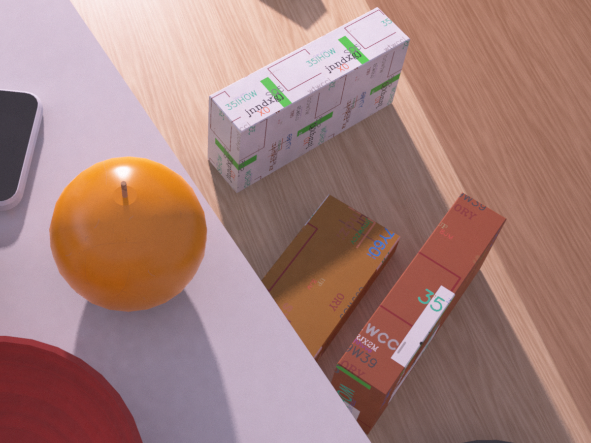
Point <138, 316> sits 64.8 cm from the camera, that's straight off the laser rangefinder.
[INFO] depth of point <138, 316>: 64.8 cm
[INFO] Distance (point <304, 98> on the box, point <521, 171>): 143 cm
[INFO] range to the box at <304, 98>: 100.4 cm
